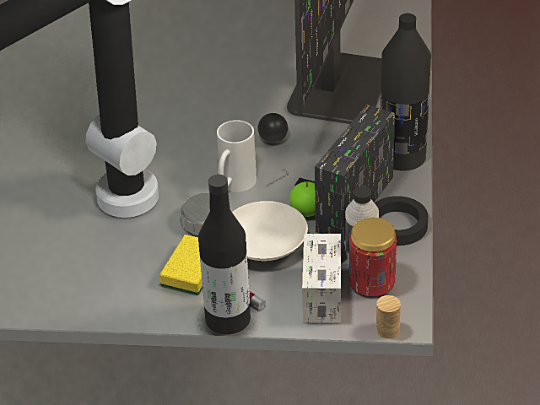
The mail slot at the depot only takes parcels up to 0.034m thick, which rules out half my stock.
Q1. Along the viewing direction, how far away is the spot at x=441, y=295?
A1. 3.78m

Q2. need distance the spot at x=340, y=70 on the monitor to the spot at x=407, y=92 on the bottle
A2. 0.35m

